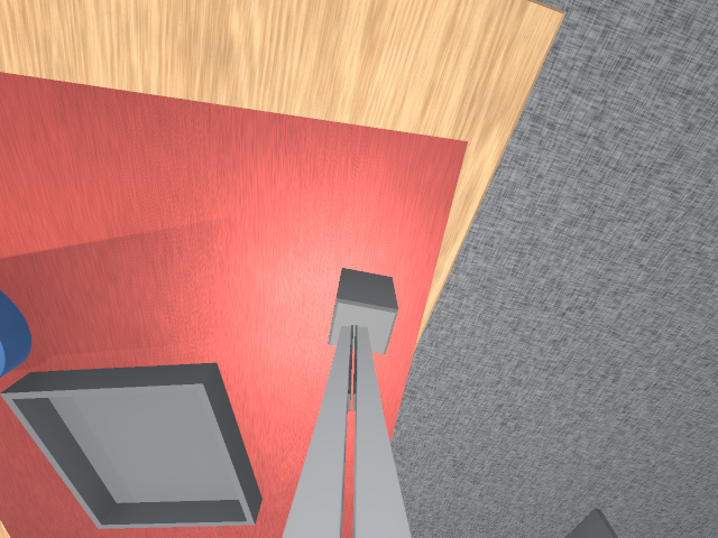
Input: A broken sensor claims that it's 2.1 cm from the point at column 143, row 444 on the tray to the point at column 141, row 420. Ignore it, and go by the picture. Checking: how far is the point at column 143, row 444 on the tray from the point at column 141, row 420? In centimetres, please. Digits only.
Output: 2.8
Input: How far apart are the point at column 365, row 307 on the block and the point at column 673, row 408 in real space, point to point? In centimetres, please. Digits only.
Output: 182.6
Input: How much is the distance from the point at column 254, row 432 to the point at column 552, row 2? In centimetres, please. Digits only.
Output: 109.7
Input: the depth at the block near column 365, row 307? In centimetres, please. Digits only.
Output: 14.7
